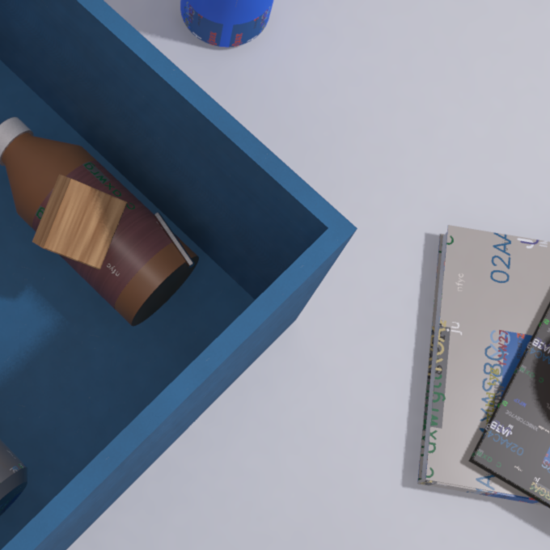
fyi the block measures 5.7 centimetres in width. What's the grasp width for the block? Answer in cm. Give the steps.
Real span: about 5.7 cm (your figure)
No estimate is needed, so the answer is 5.7 cm.
